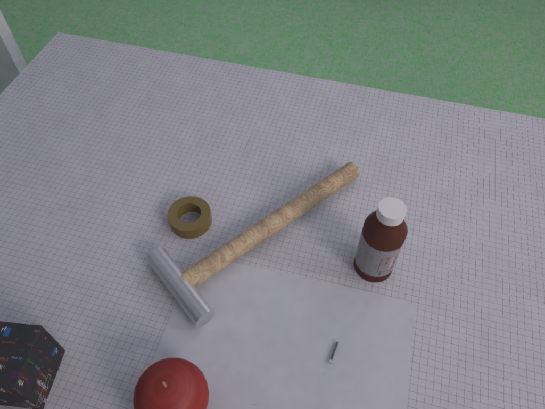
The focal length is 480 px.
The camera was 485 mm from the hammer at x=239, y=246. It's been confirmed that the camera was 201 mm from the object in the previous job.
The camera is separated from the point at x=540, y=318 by 461 mm.
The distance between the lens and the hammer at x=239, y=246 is 485 mm.
